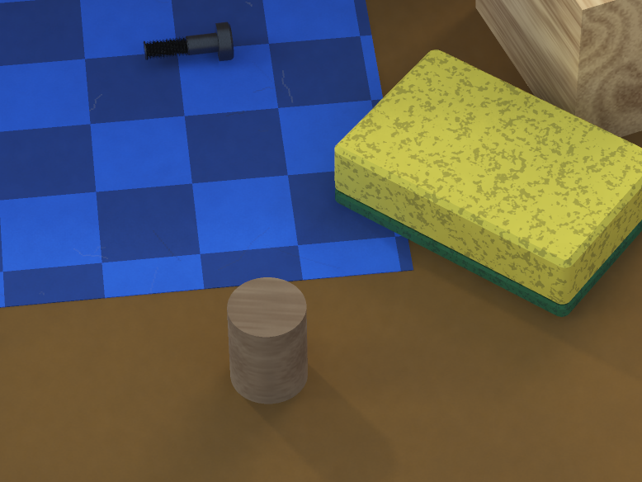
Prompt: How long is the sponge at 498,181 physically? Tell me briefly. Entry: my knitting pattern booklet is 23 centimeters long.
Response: The true length of the sponge at 498,181, not its pixel size, is 10.9 centimeters.

